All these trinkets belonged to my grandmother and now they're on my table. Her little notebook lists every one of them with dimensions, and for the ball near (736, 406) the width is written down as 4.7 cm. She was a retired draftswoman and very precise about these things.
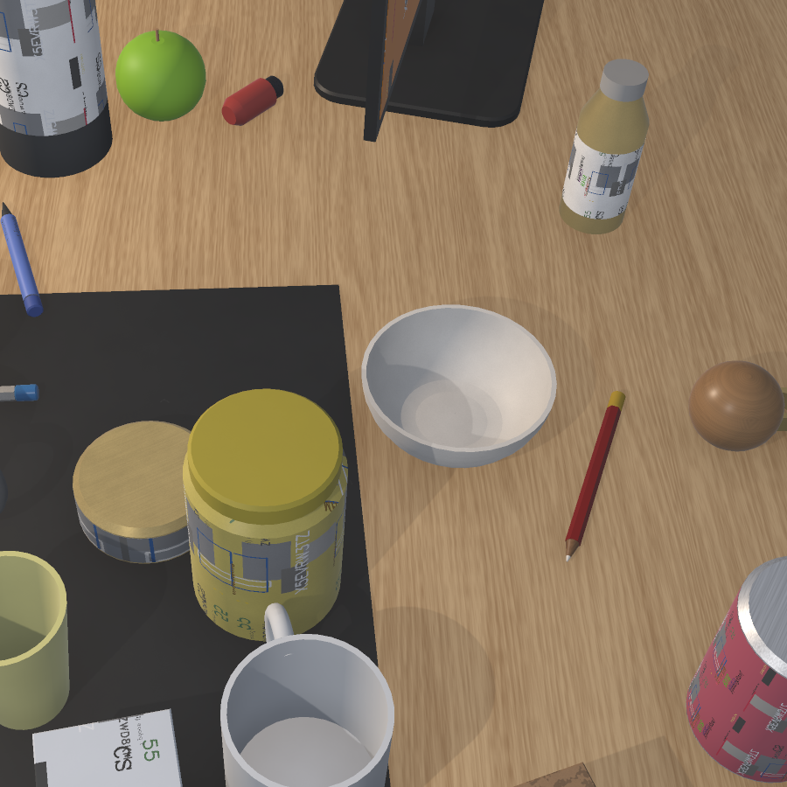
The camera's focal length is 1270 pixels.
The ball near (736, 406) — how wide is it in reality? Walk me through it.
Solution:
Real size ≈ 4.7 cm (given)
So the width is 4.7 cm.
